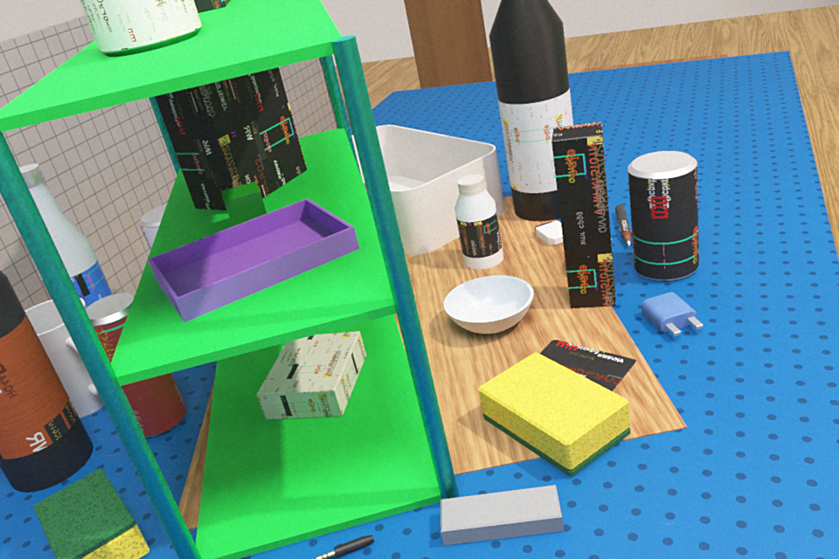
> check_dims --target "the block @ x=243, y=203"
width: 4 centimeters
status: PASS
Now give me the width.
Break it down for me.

Actual size ≈ 4.0 cm (as stated)
Answer: 4.0 cm
